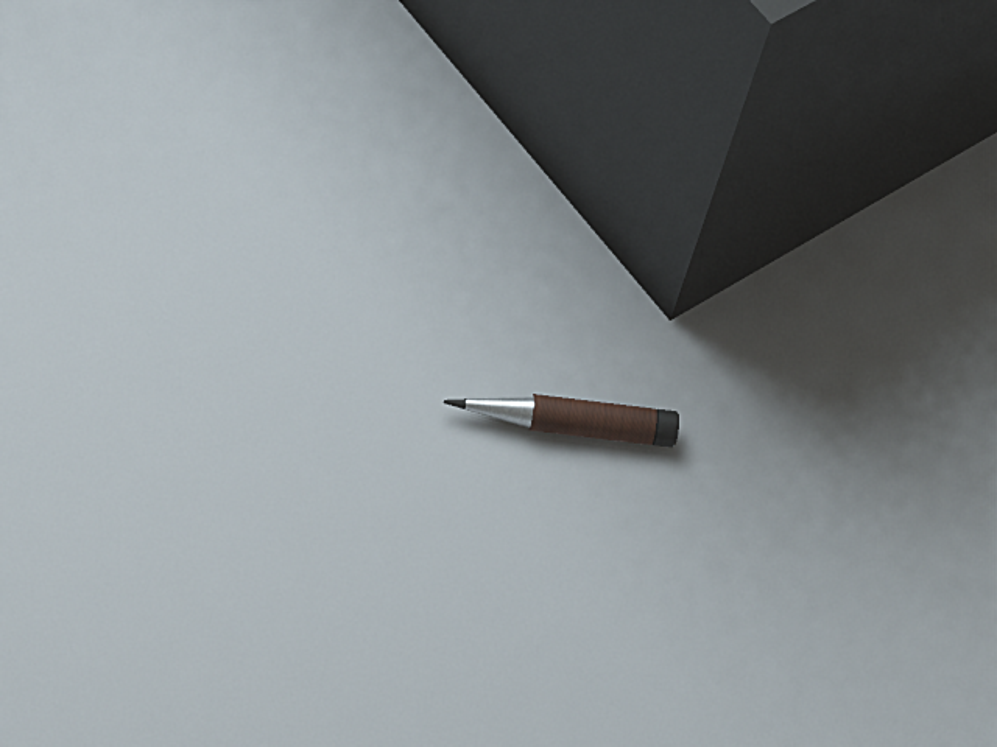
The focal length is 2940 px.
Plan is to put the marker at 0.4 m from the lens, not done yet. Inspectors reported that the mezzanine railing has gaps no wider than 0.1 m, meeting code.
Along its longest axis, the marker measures 0.1 m.
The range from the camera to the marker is 1.3 m.
